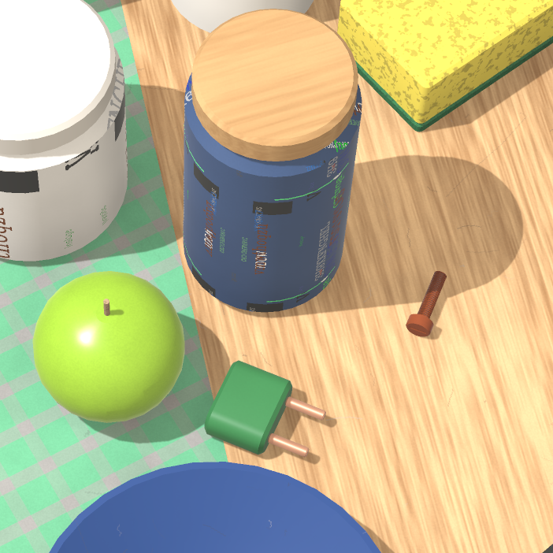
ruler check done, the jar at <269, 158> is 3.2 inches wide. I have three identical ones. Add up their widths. 9.6 inches
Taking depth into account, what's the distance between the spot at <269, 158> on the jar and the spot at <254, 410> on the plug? 5.7 inches
